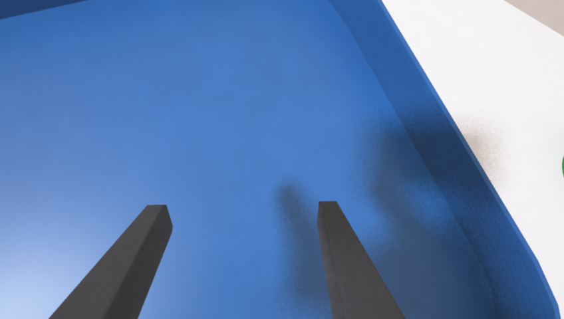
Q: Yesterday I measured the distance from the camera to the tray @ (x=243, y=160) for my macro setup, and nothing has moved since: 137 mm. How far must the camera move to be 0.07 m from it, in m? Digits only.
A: 0.067
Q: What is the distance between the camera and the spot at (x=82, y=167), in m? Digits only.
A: 0.125
